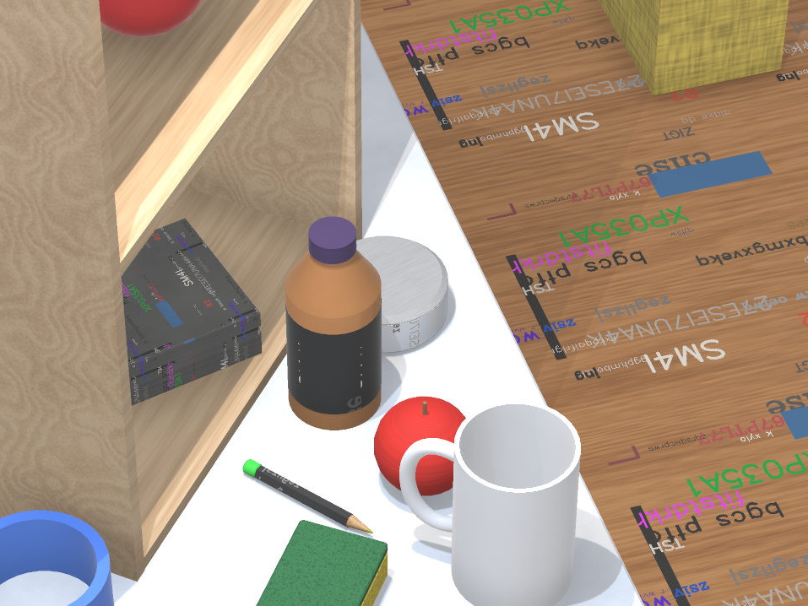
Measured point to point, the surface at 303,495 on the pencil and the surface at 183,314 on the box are 0.15 meters apart.
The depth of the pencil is 1.98 meters.
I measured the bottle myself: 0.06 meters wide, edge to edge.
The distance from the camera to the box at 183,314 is 2.04 meters.
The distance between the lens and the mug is 1.86 meters.
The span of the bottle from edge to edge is 0.06 meters.
